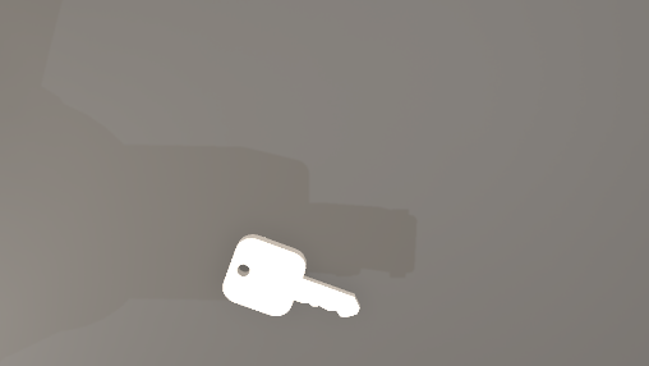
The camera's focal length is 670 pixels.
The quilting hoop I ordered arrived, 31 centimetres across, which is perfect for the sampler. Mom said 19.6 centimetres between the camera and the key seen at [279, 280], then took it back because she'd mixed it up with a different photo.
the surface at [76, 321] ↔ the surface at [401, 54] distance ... 13.5 centimetres
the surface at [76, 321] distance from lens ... 21.9 centimetres
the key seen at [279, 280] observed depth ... 21 centimetres
